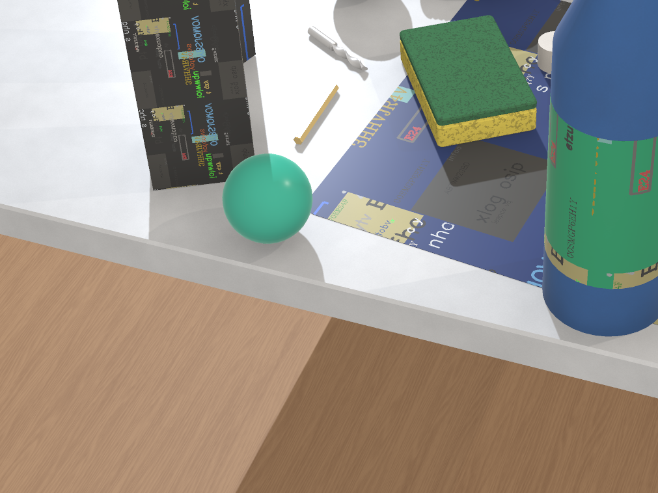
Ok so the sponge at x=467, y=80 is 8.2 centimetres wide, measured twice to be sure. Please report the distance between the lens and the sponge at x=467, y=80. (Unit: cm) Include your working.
Actual size ~ 8.2 cm (from the question)
Opposite edges: (414, 90), (520, 70)
Size in the image = sqrt((520 - 414)**2 + (90 - 70)**2) = 108 px
Focal length ~ 1510 px
Depth = focal length * actual size / size in the image = 1510 * 8.2 / 108 = 114.6 cm
